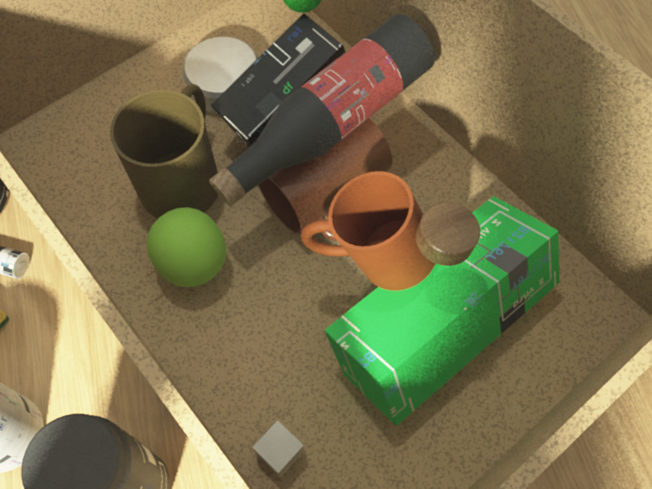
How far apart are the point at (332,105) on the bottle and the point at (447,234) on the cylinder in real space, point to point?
about 16.6cm
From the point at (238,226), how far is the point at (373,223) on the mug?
about 15.5cm
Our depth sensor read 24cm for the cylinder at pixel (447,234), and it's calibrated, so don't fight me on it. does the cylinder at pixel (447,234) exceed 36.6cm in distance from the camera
no
